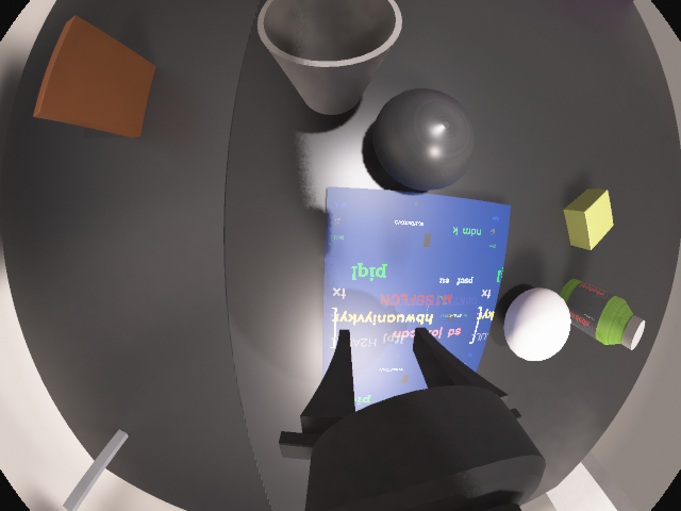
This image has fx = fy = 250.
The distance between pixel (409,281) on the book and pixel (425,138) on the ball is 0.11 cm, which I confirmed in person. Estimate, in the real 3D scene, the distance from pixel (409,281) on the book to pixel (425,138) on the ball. That 0.11 cm doesn't fit this picture. I'd estimate 0.108 metres.
